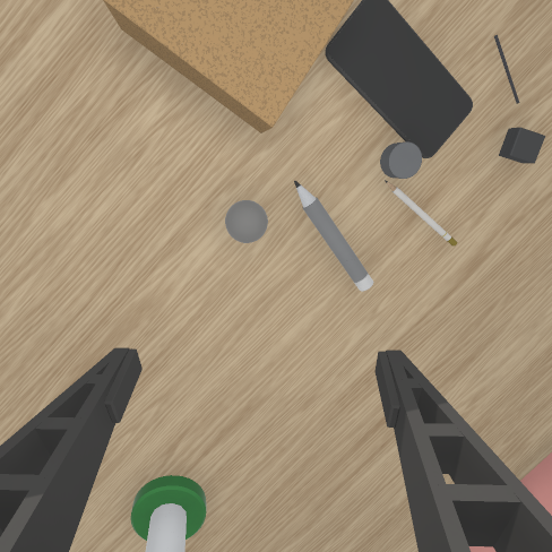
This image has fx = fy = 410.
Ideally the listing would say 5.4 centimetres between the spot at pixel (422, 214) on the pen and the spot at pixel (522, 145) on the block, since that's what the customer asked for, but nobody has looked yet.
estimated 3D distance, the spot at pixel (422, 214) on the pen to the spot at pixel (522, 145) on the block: 12.5 centimetres
